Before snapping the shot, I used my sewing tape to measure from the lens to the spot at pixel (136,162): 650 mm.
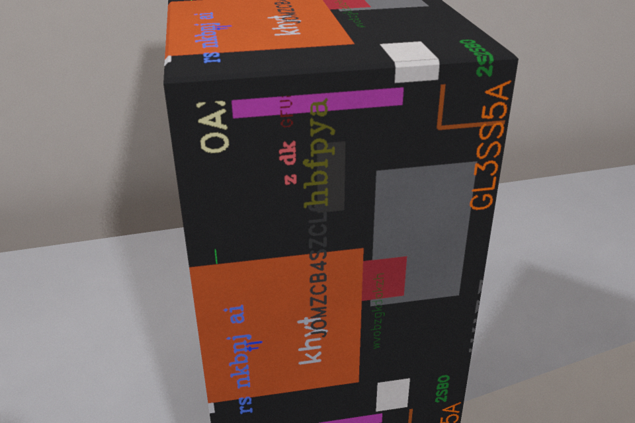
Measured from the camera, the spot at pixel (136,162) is 650 mm away.
